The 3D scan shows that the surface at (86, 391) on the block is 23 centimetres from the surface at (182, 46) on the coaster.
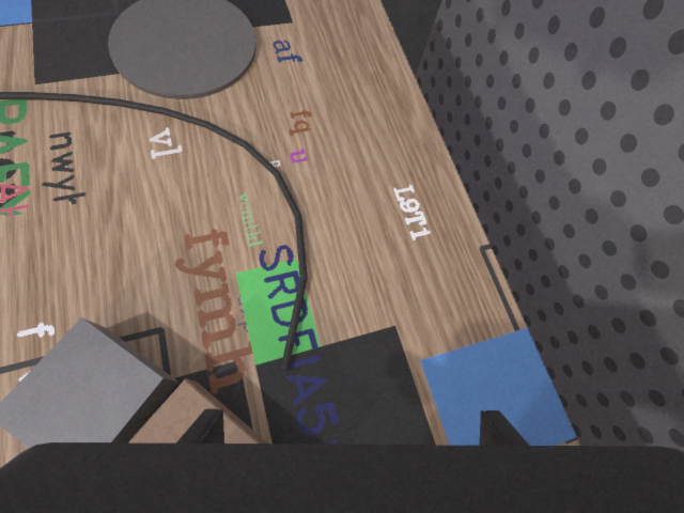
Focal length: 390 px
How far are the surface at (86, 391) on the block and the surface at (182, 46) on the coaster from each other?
It's 23 centimetres.

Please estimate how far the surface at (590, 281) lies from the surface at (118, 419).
I get 41.3 centimetres.

